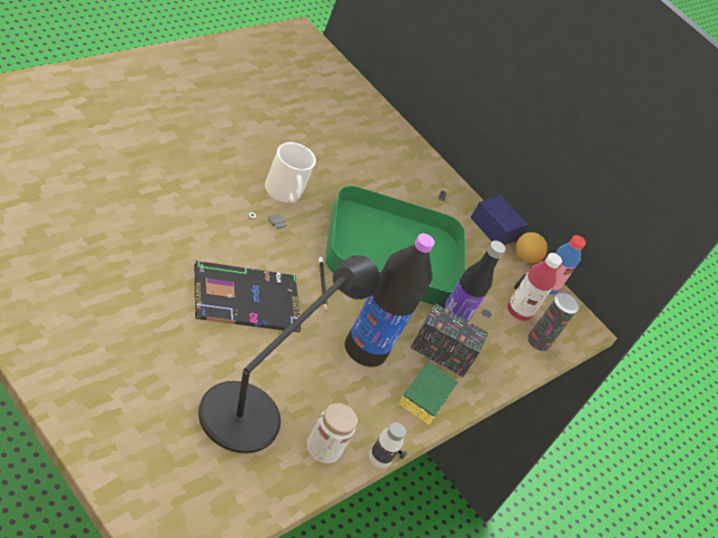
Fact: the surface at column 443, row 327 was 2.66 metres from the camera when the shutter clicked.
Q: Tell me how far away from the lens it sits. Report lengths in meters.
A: 2.66 metres
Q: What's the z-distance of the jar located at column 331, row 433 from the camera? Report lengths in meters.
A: 2.33 metres
